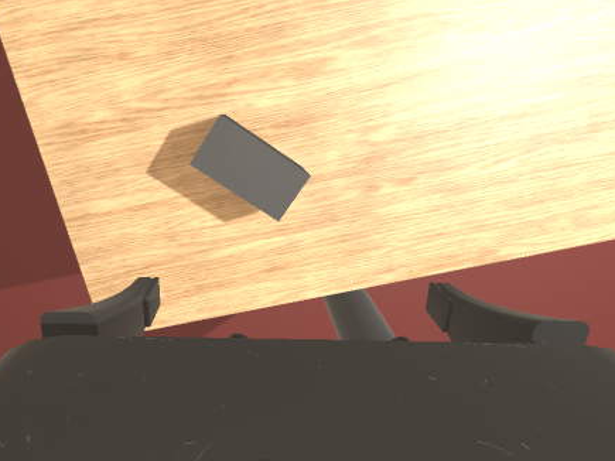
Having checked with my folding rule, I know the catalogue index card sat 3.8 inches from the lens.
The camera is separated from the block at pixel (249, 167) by 14.6 inches.
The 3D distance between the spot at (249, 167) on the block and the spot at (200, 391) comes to 12.6 inches.
